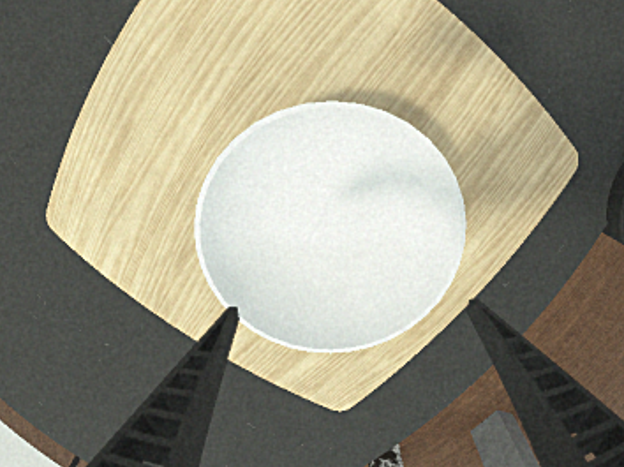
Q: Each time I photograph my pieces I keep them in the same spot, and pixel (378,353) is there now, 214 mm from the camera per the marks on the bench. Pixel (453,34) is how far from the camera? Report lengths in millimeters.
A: It's 137 mm away.
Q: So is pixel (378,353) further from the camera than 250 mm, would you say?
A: No
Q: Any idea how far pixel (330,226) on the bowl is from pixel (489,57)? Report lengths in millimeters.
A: Straight line: 127 mm.
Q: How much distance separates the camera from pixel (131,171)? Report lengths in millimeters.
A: That's 170 mm.
